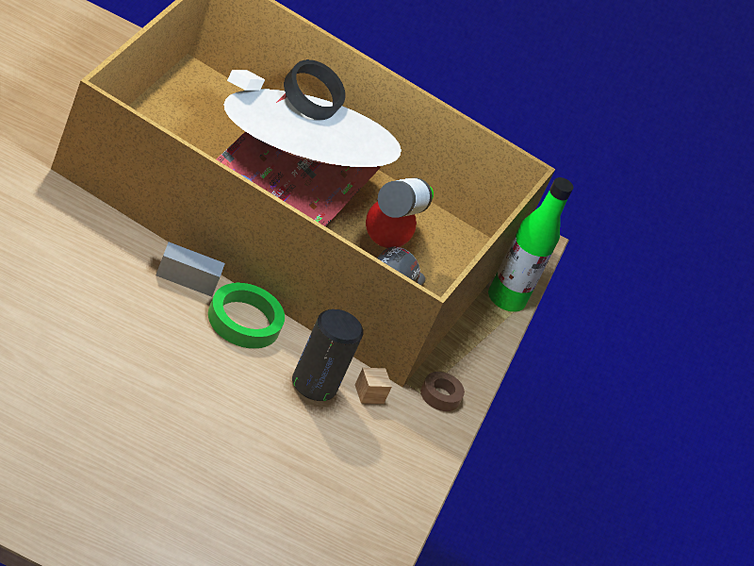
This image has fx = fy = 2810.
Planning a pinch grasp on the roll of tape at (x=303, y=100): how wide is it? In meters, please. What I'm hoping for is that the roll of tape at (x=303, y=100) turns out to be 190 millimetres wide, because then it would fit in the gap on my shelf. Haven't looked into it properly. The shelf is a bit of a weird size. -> 0.09
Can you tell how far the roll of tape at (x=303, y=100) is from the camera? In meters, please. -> 4.12
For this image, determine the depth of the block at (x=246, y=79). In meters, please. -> 4.09
